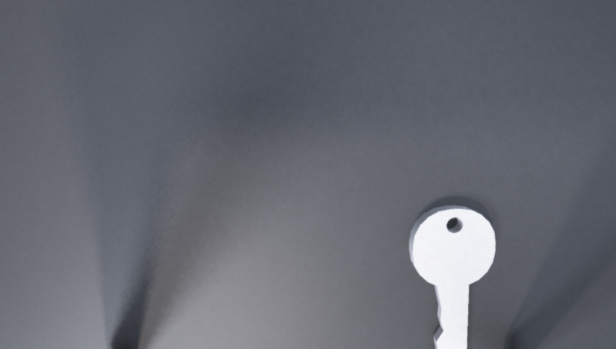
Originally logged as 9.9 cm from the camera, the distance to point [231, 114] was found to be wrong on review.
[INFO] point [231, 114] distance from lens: 8.5 cm
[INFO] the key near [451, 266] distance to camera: 8.8 cm
